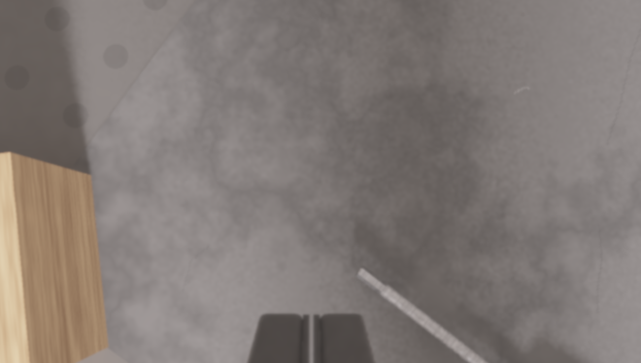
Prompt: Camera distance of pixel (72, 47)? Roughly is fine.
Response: Roughly 25 cm

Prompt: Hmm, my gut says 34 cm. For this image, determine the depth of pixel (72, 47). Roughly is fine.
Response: Roughly 25 cm

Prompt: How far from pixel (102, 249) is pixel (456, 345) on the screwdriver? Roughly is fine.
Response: Roughly 12 cm

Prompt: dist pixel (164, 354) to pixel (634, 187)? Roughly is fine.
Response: Roughly 17 cm

